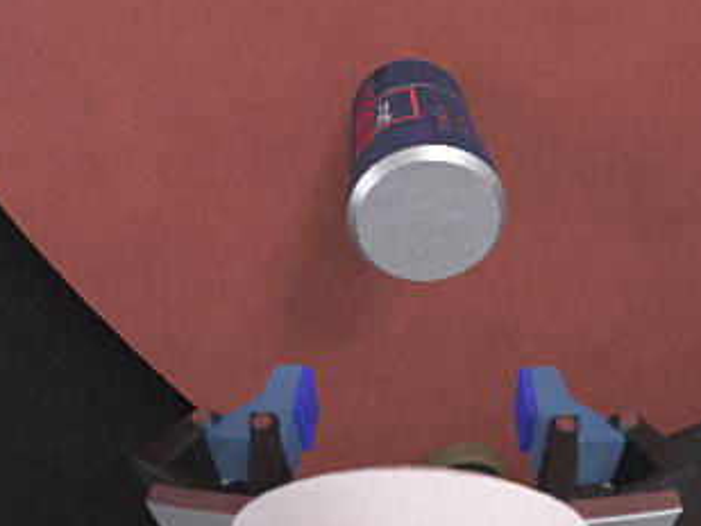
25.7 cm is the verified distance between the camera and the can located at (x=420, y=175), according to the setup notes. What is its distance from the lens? 25.7 cm
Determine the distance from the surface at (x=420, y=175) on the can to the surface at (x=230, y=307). 30 cm
